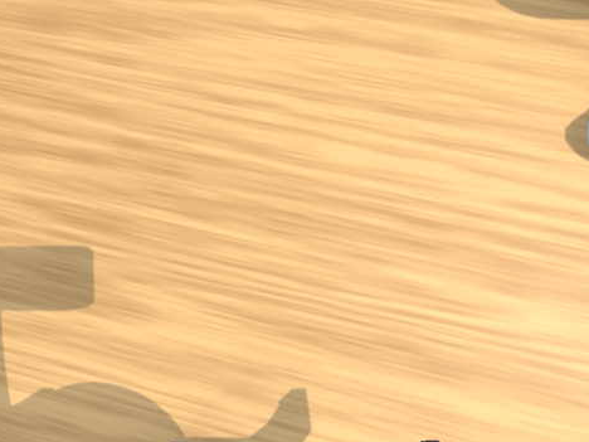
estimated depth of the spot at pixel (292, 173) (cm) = 27
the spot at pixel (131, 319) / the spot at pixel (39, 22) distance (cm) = 16
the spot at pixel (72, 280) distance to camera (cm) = 27
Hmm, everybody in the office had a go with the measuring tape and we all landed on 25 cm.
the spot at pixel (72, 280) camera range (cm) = 25
